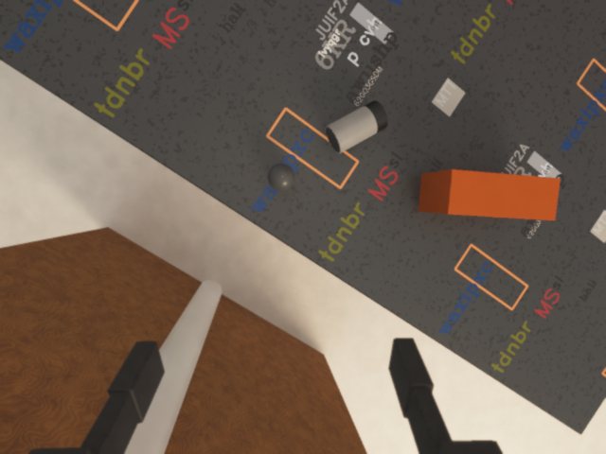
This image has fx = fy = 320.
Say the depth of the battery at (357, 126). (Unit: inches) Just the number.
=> 13.3
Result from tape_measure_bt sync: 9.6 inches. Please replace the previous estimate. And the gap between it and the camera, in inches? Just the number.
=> 9.6
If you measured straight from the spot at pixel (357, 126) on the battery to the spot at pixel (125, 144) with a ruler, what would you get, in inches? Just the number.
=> 30.5
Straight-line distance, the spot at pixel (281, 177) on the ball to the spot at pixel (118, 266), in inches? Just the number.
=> 22.5
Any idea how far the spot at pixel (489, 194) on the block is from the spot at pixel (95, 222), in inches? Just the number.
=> 35.3
